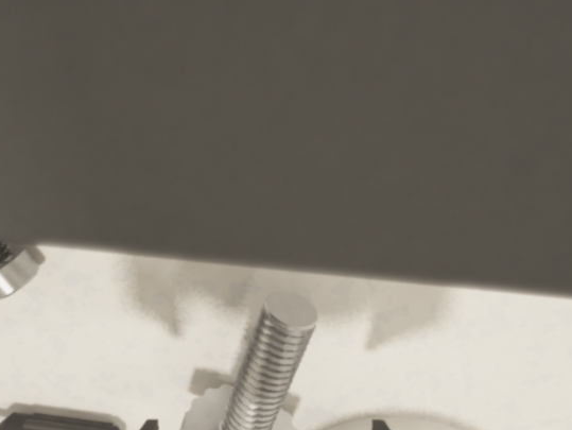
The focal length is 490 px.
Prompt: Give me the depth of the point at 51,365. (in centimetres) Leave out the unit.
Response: 17.3

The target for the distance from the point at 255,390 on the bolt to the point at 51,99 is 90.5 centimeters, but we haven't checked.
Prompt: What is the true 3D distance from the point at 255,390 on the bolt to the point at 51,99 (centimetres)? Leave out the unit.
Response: 11.8

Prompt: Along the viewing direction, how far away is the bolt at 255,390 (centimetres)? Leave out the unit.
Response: 13.9

